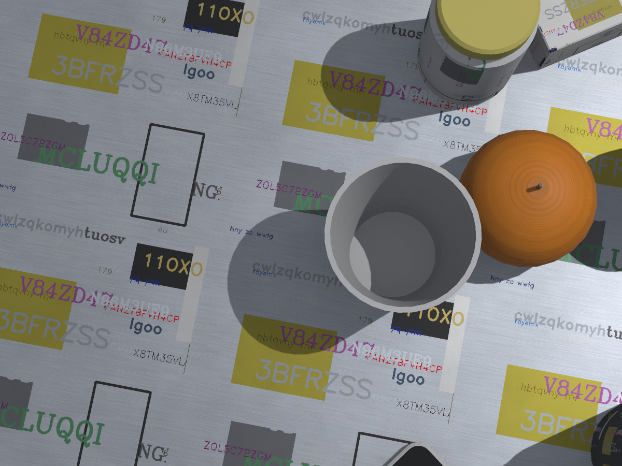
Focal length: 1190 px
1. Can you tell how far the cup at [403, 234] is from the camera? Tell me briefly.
Approximately 72.5 centimetres.
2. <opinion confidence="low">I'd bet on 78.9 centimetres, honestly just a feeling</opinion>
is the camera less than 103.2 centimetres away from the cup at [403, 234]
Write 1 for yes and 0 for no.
1
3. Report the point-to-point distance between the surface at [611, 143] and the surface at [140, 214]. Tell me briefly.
About 29.4 centimetres apart.
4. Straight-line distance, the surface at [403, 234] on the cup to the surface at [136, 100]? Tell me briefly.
~18.6 centimetres
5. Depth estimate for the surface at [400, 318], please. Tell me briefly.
72.2 centimetres or so.
